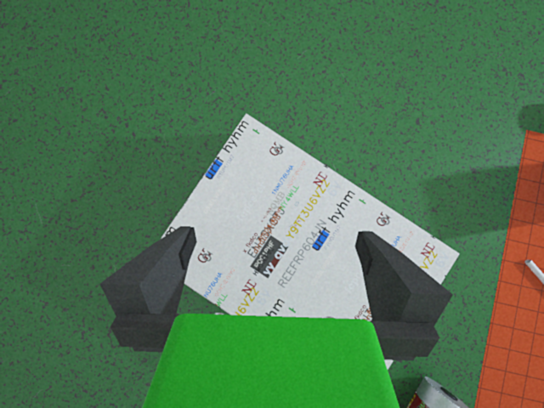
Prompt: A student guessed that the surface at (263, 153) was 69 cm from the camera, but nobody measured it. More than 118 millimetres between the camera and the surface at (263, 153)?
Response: Yes

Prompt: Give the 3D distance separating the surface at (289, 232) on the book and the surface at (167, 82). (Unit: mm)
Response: 158

